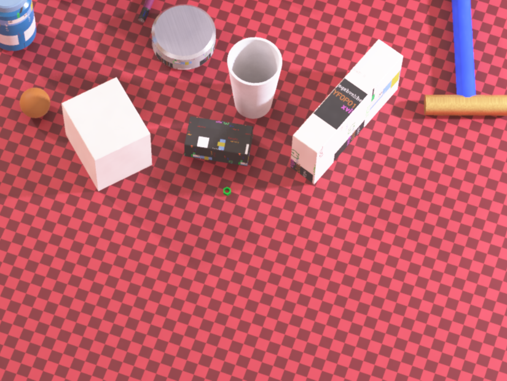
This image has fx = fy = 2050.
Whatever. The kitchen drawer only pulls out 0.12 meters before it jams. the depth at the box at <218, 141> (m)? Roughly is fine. 2.6 meters
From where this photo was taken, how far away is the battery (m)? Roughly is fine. 2.8 meters
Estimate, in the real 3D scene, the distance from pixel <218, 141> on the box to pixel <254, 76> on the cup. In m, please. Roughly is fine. 0.1 meters
